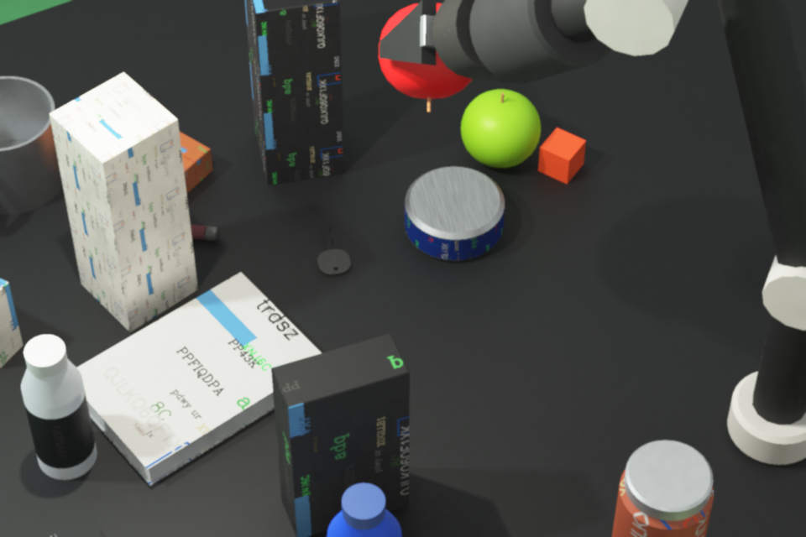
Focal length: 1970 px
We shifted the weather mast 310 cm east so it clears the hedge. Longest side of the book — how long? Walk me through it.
Depth ≈ 158.0 cm
Edges: (104, 432), (286, 319)
Size in pixels = √((286 − 104)² + (432 − 319)²) = 214 px
Real size = depth × size in pixels ÷ focal length = 158.0 × 214 ÷ 1970 = 17.2 cm
